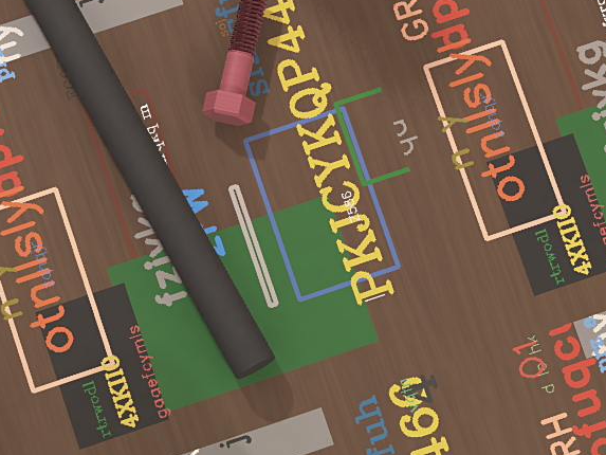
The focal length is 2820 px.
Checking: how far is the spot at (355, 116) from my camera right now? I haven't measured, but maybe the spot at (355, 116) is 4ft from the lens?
Approx. 5.3ft.
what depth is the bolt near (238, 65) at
Approx. 5.3ft.
